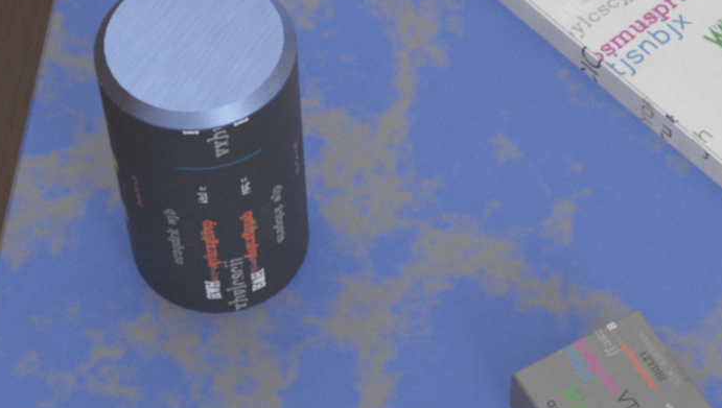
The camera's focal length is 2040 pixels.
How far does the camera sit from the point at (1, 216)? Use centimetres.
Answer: 173.1 cm.
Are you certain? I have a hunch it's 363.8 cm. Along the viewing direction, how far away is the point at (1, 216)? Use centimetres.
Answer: 173.1 cm.
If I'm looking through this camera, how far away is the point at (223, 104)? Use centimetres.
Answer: 64.4 cm.
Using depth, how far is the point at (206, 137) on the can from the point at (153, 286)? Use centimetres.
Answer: 11 cm.
